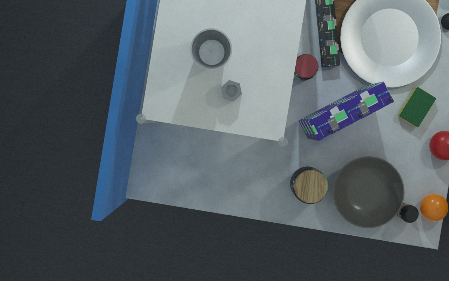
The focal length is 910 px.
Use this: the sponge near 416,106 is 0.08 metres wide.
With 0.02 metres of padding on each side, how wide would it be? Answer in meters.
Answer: 0.12
